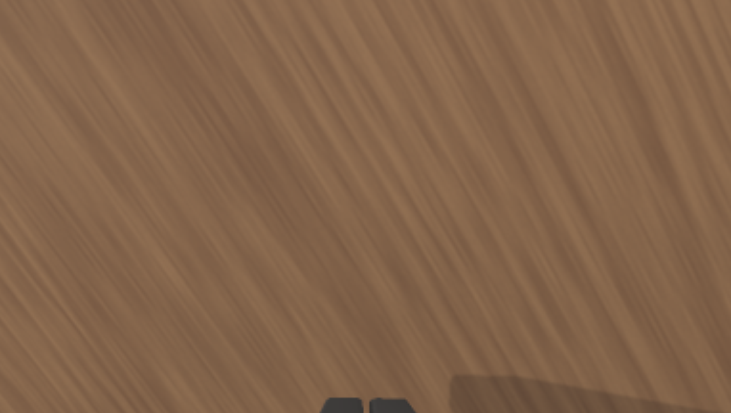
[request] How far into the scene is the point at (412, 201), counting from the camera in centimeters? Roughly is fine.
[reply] 12 centimeters
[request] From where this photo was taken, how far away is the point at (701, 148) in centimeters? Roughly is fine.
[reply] 11 centimeters
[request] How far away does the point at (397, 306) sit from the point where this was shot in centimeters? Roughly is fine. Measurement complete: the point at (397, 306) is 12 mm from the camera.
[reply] About 12 centimeters, going by the photo. Is 12 mm a typo?
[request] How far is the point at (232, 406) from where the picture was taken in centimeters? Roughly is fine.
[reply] 13 centimeters
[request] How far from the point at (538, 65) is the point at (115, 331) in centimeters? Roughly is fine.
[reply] 7 centimeters
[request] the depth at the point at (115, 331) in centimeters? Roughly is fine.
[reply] 13 centimeters
